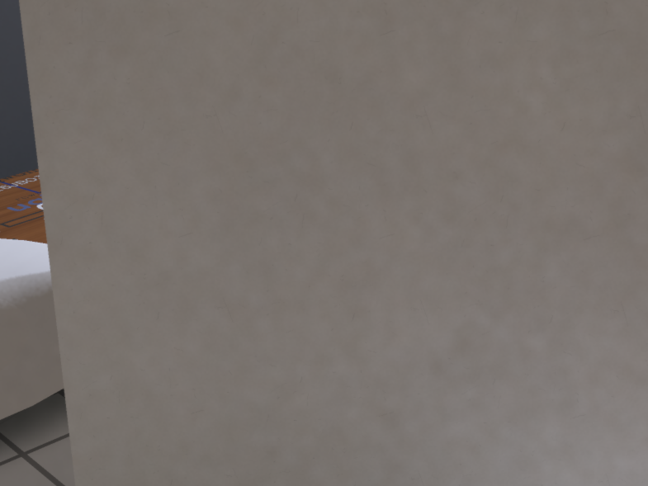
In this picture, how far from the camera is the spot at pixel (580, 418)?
298 millimetres.
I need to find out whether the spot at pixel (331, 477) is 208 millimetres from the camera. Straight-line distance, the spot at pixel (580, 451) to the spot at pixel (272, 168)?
127 millimetres.
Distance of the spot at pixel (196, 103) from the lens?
271 millimetres.
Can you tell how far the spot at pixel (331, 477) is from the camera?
311 millimetres.
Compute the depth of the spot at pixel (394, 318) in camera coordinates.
290 millimetres.
